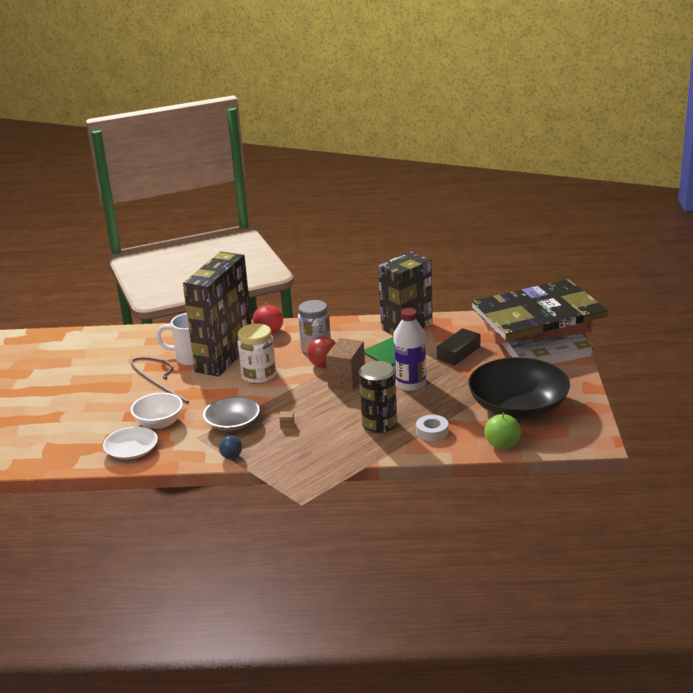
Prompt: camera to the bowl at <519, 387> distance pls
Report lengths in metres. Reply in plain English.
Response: The z-distance from the camera to the bowl at <519, 387> is 2.23 m.

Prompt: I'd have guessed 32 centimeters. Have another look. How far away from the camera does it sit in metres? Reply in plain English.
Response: The z-distance from the camera to the bowl at <519, 387> is 2.23 m.

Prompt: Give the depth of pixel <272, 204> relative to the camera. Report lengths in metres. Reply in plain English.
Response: The distance from the camera to pixel <272, 204> is 4.74 m.

